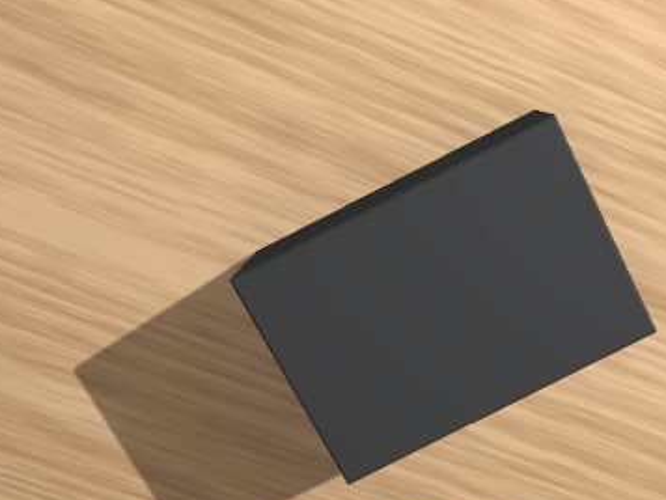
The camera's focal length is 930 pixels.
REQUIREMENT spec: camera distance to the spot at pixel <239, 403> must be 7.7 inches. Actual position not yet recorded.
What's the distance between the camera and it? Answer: about 10.8 inches
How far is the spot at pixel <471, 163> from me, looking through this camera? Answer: about 8.5 inches
